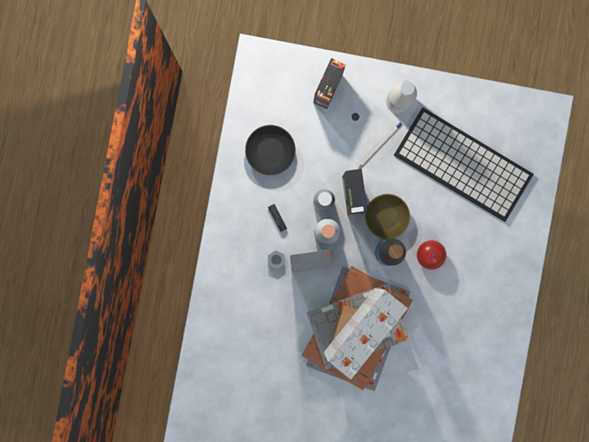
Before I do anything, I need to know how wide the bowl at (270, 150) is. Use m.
About 0.12 m across.
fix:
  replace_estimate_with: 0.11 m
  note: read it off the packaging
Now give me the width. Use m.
0.11 m, as you mentioned.
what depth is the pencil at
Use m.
It's 2.97 m away.
